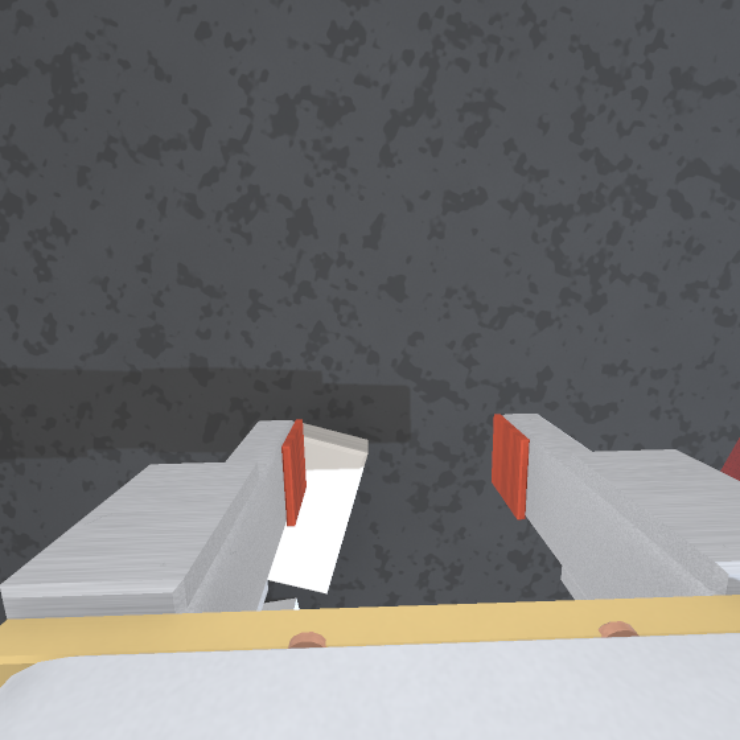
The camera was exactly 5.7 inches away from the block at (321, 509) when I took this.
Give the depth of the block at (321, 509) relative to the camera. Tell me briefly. That's 5.7 inches.
